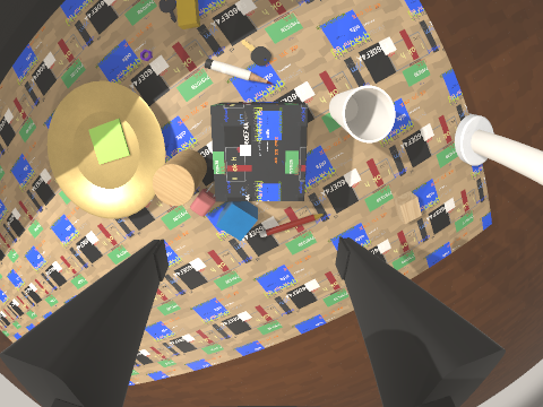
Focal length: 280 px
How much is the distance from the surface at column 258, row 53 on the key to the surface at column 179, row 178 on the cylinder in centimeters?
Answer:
20.4
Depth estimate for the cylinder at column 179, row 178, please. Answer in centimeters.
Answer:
33.2
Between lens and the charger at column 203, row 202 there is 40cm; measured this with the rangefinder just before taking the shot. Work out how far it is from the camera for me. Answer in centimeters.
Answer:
40
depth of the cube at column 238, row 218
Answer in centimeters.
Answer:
38.6
